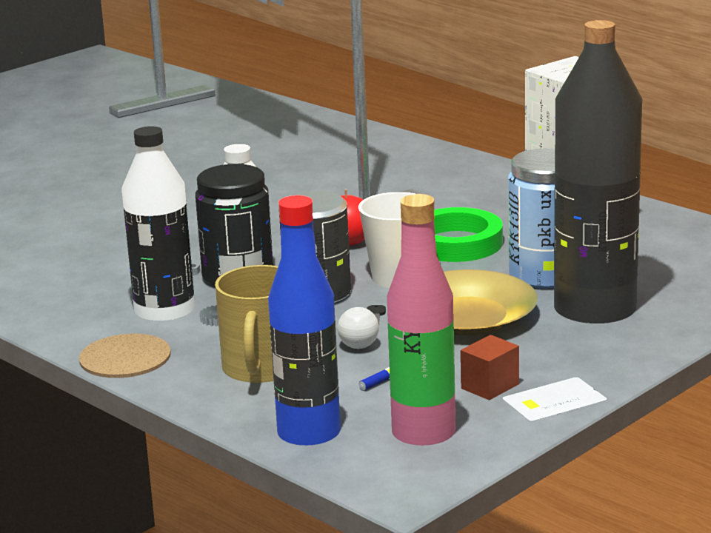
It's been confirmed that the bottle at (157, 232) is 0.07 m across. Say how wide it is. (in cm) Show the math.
Real size = 7.0 cm (as stated)
Answer: 7.0 cm
